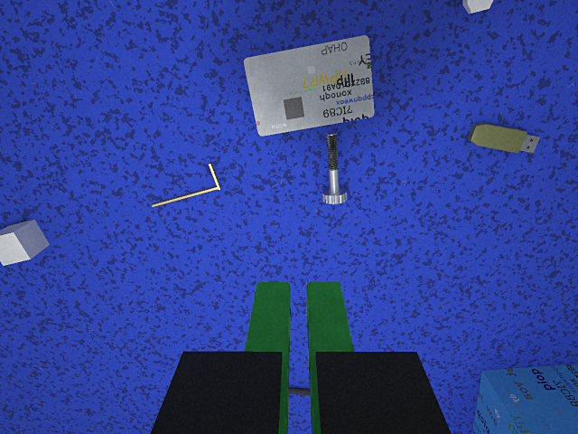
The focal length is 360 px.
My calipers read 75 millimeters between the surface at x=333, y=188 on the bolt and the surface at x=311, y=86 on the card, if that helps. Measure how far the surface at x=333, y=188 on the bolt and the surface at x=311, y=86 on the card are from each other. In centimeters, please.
It comes to 7.5 centimeters.
